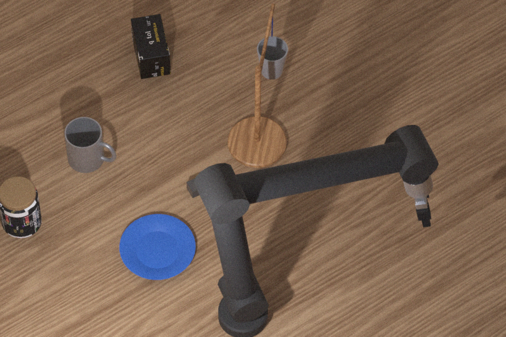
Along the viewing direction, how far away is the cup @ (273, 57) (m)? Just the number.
4.79

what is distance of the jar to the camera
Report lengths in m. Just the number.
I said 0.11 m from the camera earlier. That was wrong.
4.58

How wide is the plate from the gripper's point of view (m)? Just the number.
0.17

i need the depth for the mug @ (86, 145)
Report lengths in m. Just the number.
4.81

